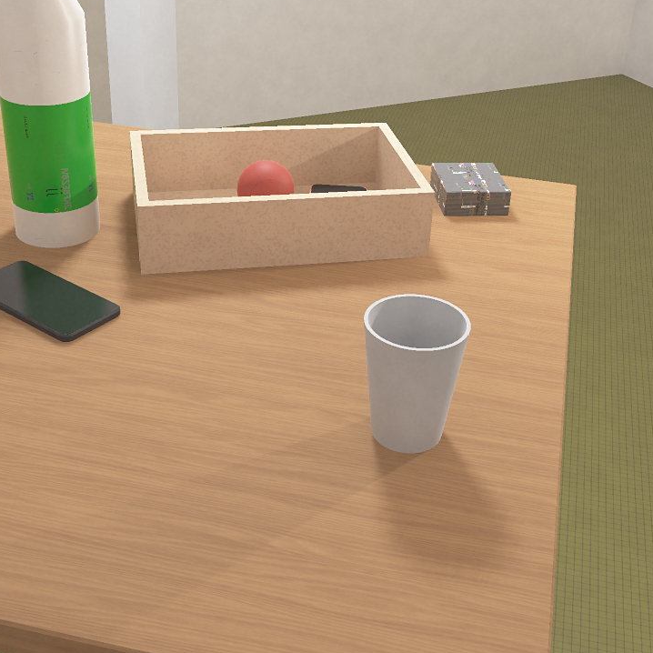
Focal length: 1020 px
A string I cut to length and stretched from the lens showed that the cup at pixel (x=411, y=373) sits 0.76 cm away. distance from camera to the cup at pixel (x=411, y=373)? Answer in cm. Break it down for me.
0.76 cm can't be right, so I'll go by the picture.
Real size ≈ 6.7 cm
Edges: (367, 373), (457, 373)
Size in the image = 457 − 367 = 90 px
Distance from the camera = focal length × real size ÷ size in the image = 1020 × 6.7 ÷ 90 = 75.9 cm
